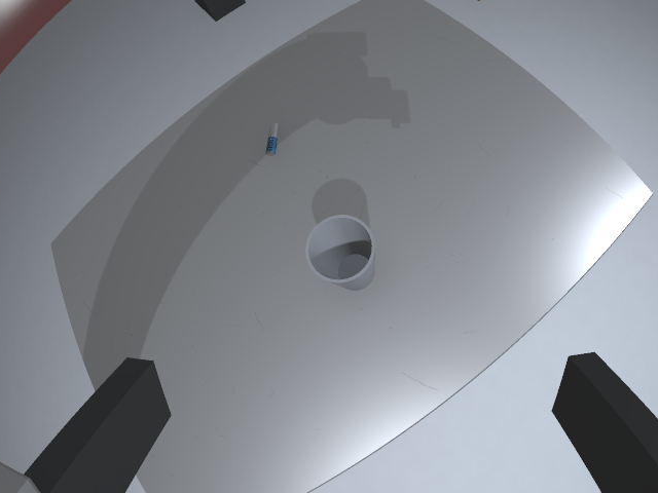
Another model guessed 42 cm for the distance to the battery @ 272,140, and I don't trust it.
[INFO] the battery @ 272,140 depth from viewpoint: 51 cm
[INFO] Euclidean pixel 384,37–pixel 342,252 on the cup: 38.7 cm
